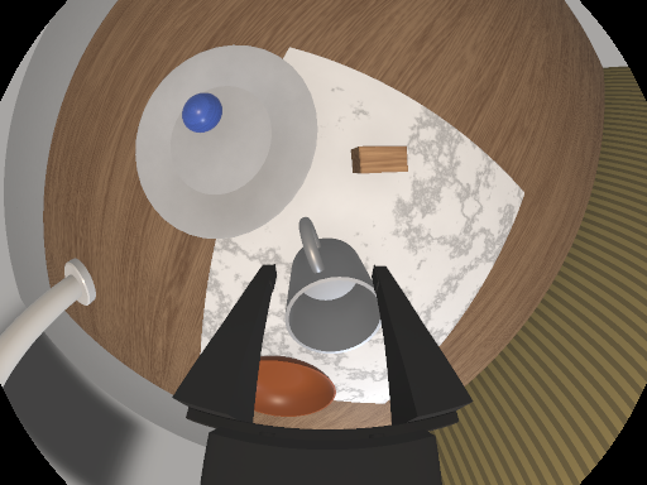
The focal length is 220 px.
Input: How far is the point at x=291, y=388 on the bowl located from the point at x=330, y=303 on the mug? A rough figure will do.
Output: 20 cm.
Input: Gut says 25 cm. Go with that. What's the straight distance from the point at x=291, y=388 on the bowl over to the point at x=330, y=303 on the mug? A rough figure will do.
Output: 20 cm.
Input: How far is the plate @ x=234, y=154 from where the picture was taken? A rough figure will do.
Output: 19 cm.
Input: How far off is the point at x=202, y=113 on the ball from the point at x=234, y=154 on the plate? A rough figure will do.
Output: 6 cm.
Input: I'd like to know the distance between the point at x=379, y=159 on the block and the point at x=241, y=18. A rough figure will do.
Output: 23 cm.
